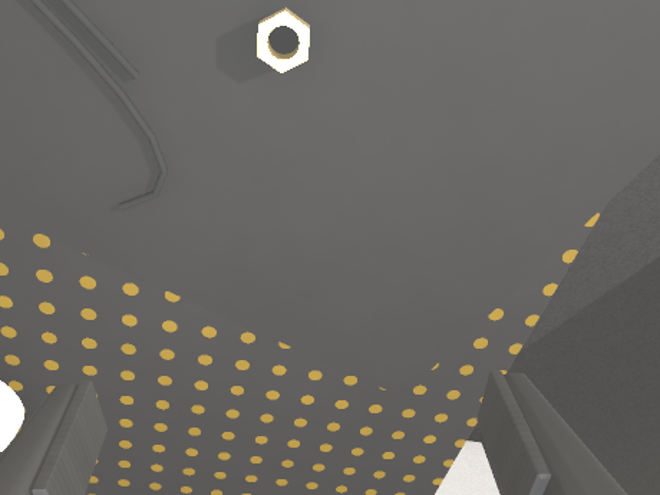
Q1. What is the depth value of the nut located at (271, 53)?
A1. roughly 25.1 cm

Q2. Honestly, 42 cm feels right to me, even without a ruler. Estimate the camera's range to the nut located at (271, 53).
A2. roughly 25.1 cm

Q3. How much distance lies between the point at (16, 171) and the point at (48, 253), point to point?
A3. roughly 5.9 cm

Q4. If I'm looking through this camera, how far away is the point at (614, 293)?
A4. roughly 120.2 cm

